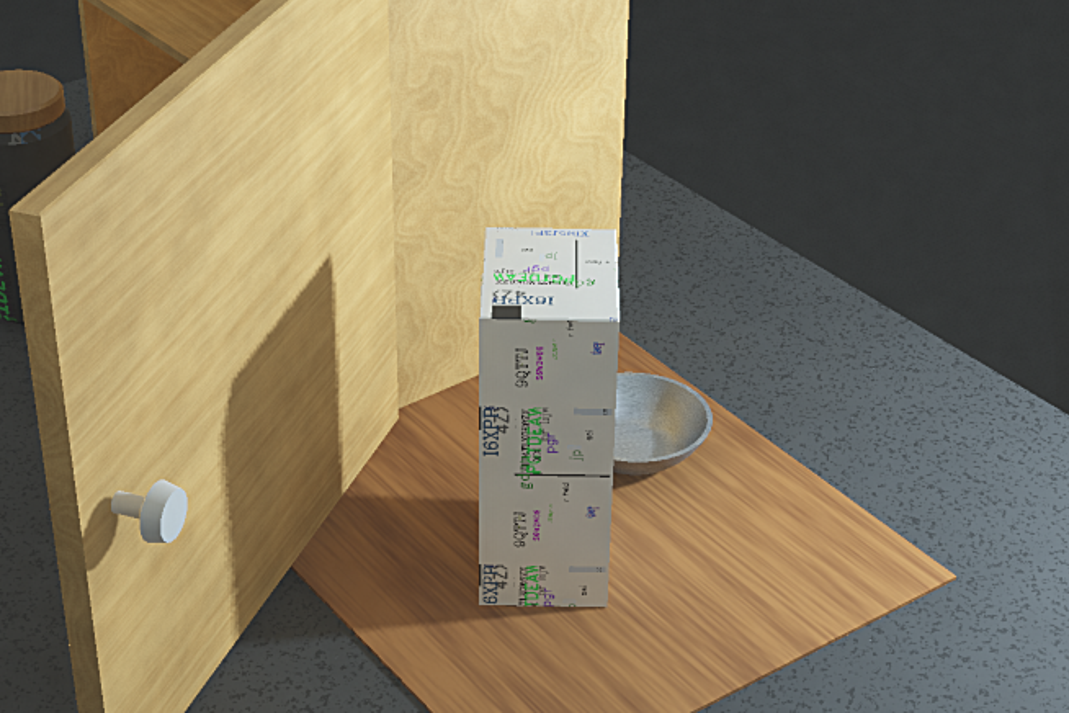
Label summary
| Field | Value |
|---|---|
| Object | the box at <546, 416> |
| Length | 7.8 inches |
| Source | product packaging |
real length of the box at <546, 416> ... 7.8 inches
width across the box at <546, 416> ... 2.6 inches
